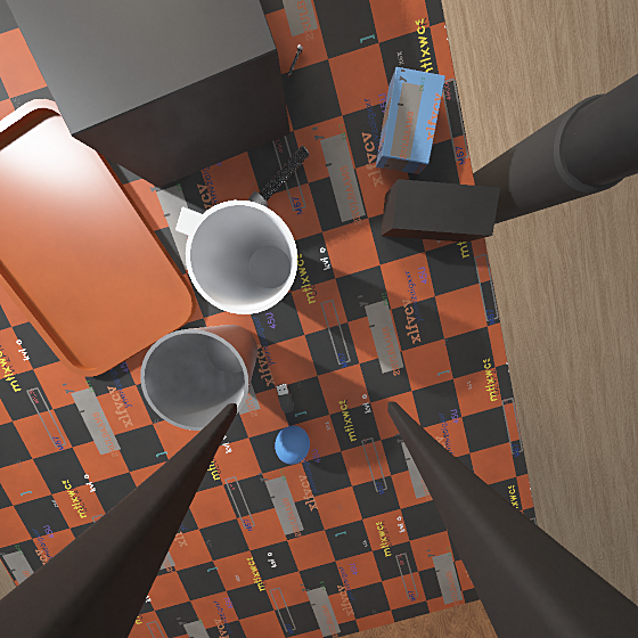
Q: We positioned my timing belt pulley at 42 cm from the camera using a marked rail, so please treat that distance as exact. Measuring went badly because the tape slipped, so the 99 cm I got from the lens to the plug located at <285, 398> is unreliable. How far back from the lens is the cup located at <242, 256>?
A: 24.8 cm.
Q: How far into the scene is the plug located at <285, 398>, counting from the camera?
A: 29 cm.
